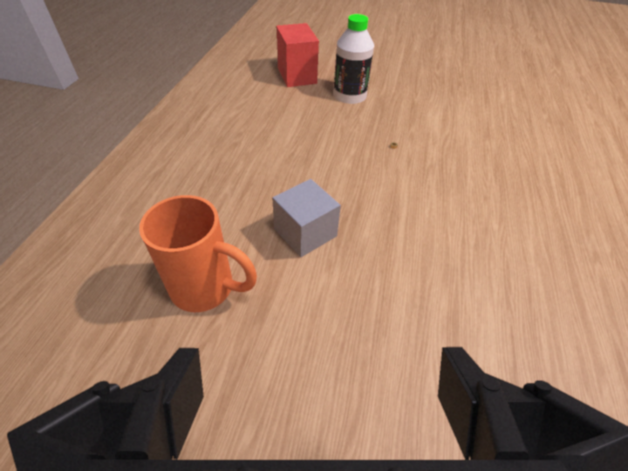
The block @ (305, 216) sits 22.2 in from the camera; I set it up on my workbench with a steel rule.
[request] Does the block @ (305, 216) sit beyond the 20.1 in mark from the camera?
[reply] Yes
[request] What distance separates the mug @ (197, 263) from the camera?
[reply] 18.3 in
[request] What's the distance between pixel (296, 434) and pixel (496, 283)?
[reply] 14.4 in
